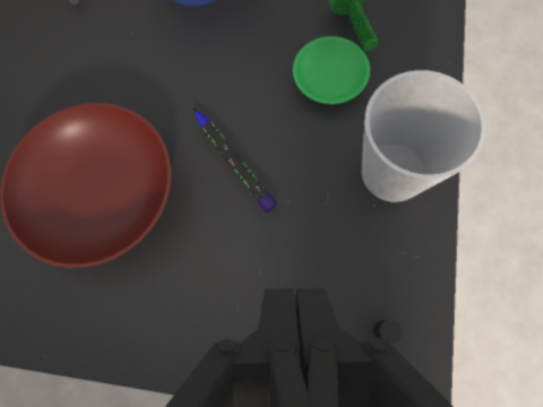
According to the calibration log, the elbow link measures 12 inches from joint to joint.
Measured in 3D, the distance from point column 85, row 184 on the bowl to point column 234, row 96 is 6.7 inches.
